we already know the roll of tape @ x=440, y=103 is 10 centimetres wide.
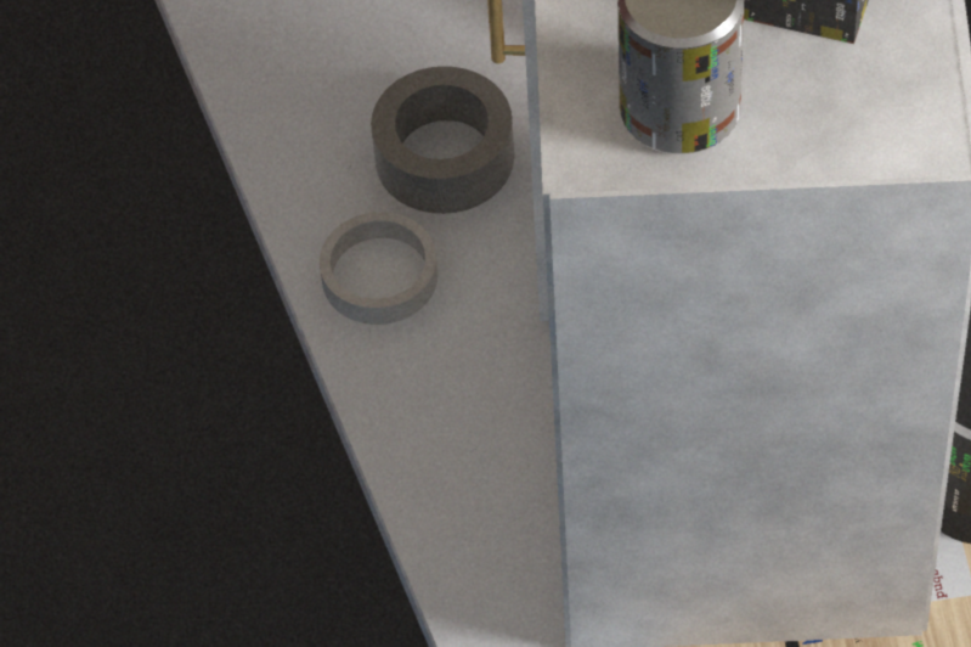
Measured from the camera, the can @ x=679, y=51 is 170 centimetres away.
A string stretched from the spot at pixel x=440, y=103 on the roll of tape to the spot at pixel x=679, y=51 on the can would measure 73 centimetres.
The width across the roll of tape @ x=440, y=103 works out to 10 centimetres.
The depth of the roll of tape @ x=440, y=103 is 241 centimetres.
